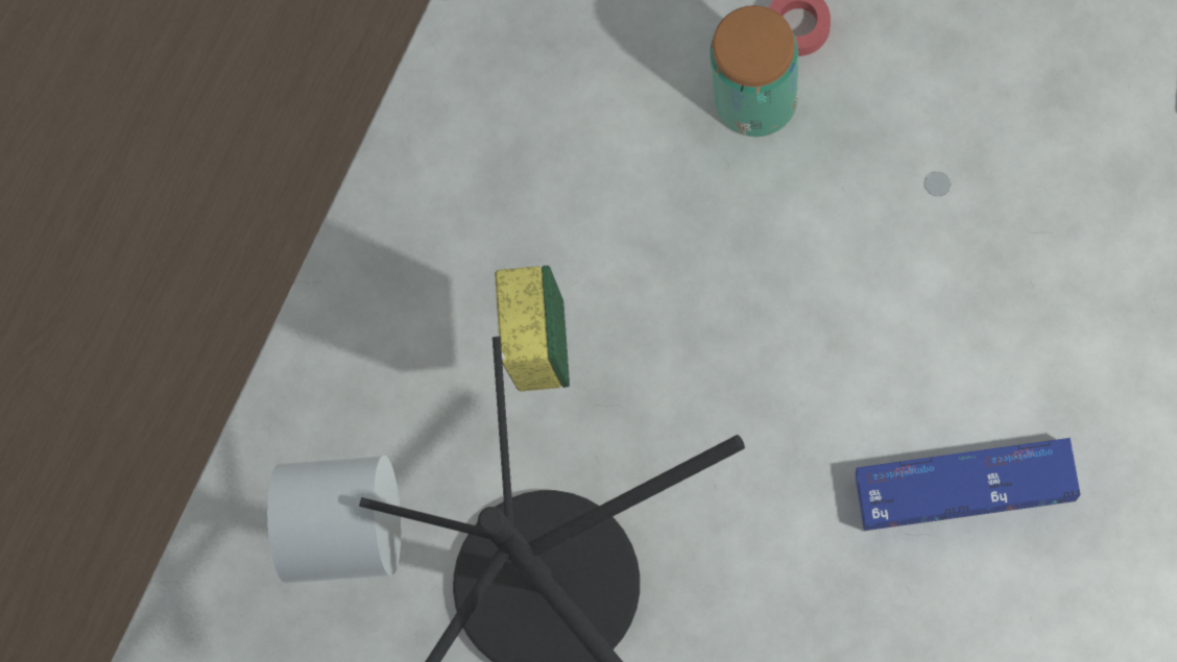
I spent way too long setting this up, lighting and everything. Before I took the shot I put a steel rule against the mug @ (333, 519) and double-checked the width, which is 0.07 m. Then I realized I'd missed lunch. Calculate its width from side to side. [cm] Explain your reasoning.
Real size ≈ 7.0 cm (your figure)
There's nothing to calculate: the width is 7.0 cm.
